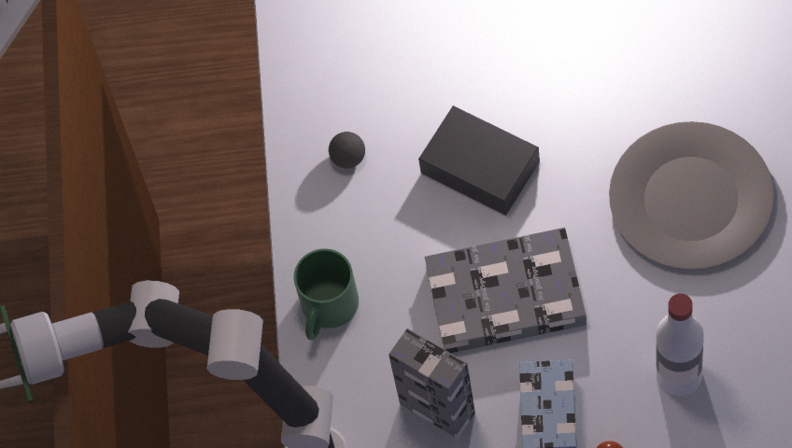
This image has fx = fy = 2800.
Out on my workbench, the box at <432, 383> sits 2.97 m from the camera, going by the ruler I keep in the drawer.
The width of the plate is 0.18 m.
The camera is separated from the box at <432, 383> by 2.97 m.
